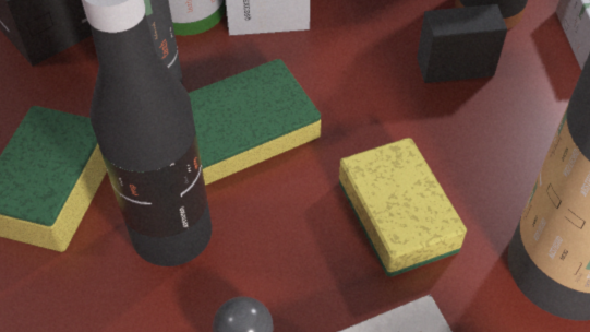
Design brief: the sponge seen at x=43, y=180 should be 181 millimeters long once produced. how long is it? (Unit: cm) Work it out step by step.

Depth ≈ 57.8 cm
Edge pixels: (11, 238), (76, 114)
Size in pixels = √((76 - 11)² + (238 - 114)²) = 140 px
Focal length ≈ 790 px
True size = depth × size in pixels / focal length = 57.8 × 140 / 790 = 10.2 cm
